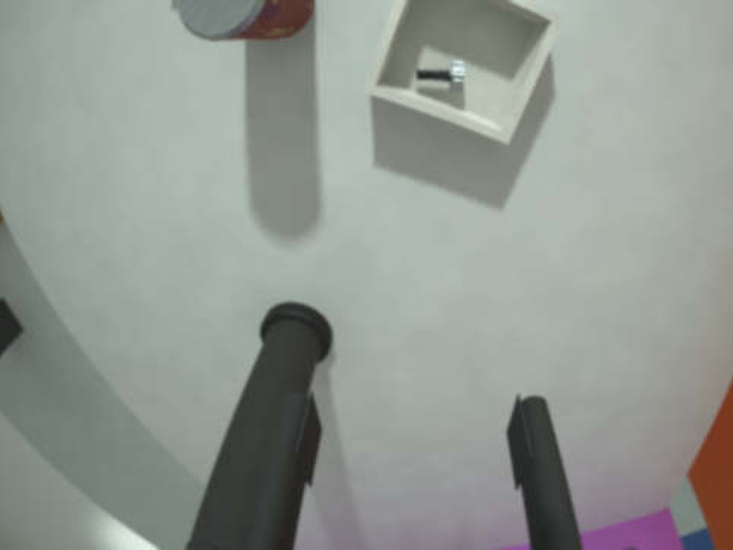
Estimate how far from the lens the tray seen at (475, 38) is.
Depth: 290mm.

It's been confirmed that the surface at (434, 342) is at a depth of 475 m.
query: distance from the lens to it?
It looks closer to 475mm, so I'd double-check that 475 m.

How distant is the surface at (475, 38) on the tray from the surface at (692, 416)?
Approximately 709mm.

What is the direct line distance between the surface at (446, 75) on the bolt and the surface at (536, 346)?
That's roughly 336mm.

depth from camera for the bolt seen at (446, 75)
About 296mm from the camera.

